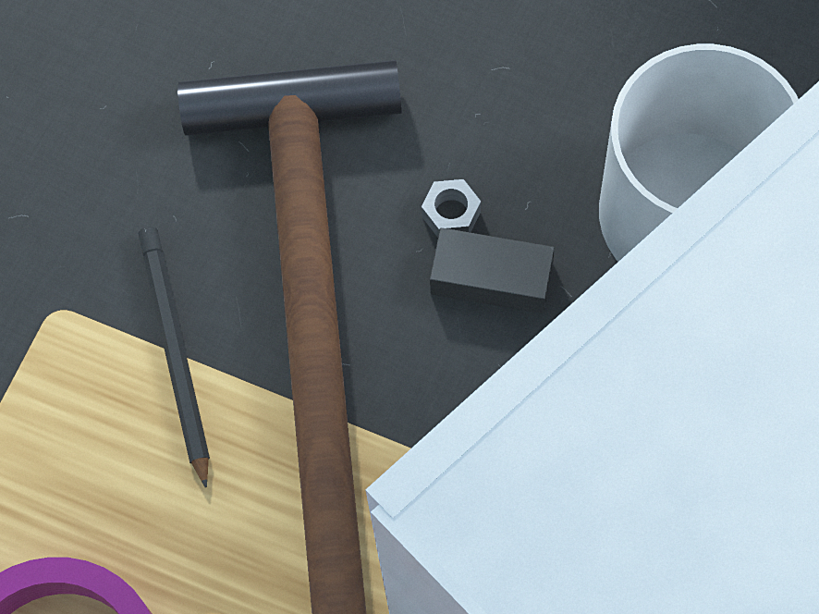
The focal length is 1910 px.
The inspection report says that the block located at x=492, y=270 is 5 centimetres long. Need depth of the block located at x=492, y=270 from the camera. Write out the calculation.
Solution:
True size = 5.0 cm, as given
Opposite edges: (433, 260), (549, 280)
Size in the image = √((549 - 433)² + (280 - 260)²) = 118 px
Depth = focal length · true size / size in the image = 1910 · 5.0 / 118 = 80.9 cm
